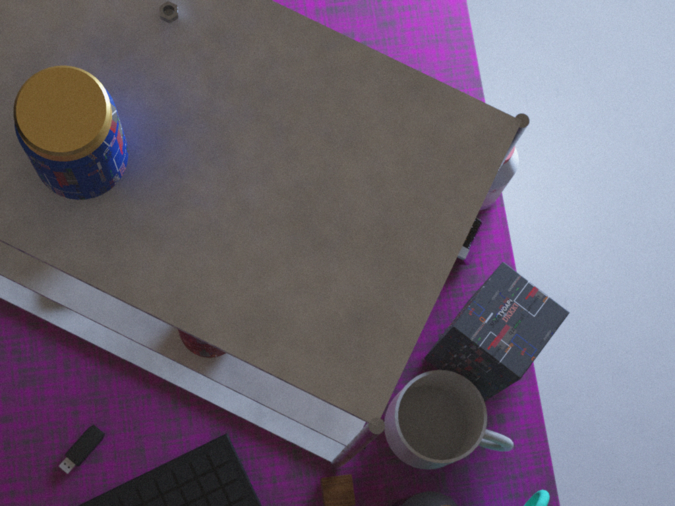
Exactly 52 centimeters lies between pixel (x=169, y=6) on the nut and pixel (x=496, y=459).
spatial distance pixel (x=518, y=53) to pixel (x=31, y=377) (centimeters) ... 104
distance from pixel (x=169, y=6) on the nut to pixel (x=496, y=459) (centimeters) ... 52
